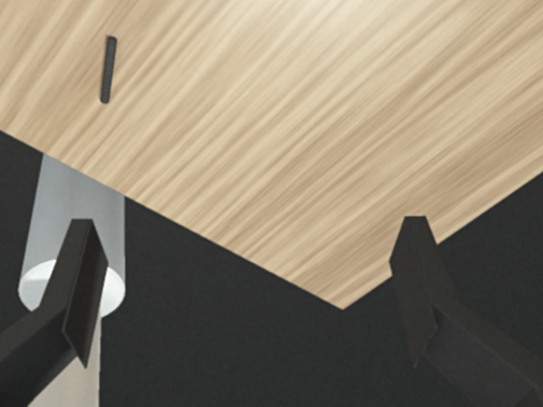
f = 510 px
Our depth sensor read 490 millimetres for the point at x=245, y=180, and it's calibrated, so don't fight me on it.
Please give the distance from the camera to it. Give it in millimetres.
490 mm.

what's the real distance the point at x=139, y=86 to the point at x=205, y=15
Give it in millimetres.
77 mm.

